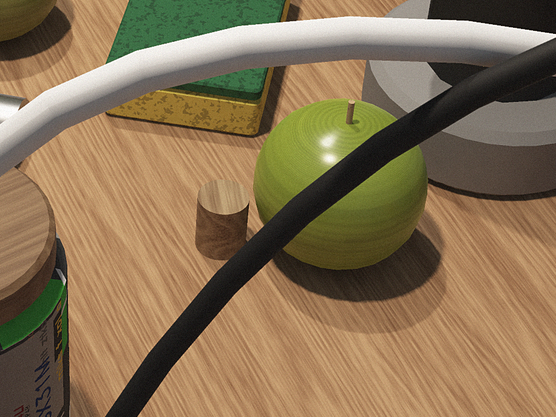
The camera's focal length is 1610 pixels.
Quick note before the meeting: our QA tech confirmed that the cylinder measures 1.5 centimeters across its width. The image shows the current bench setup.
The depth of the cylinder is 46.8 centimeters.
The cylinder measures 1.5 centimeters across.
